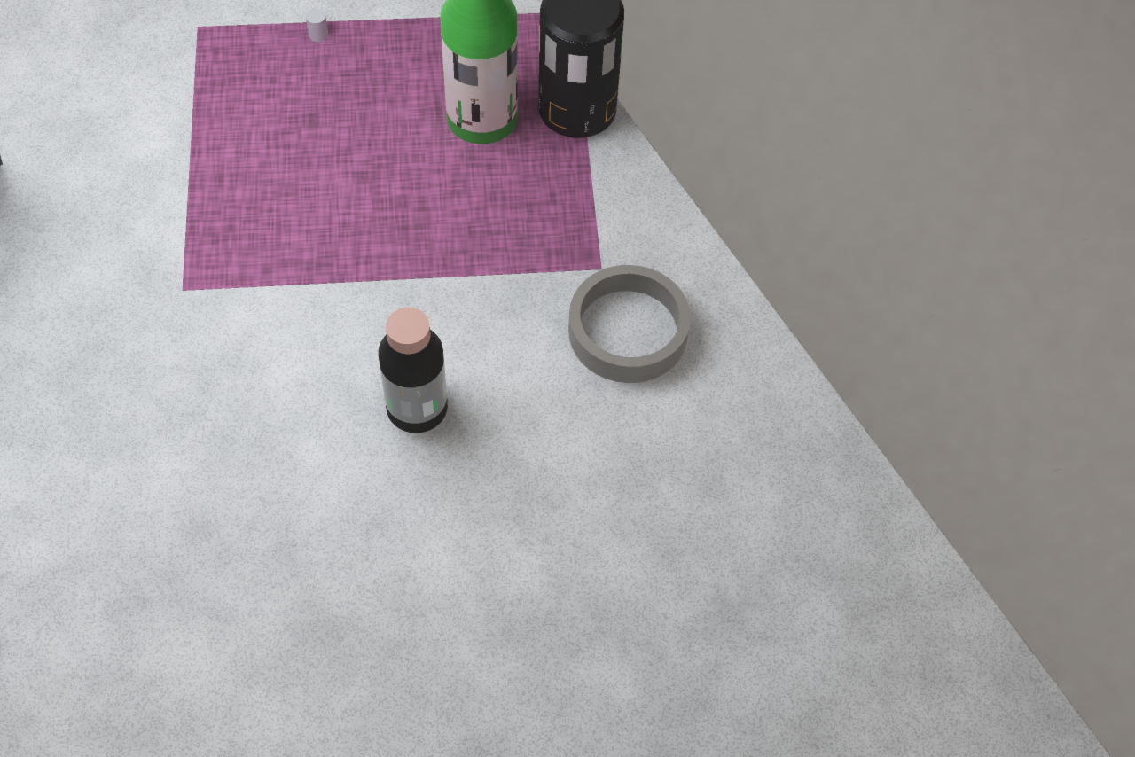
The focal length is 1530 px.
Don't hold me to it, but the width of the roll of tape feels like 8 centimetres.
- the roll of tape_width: 9 centimetres
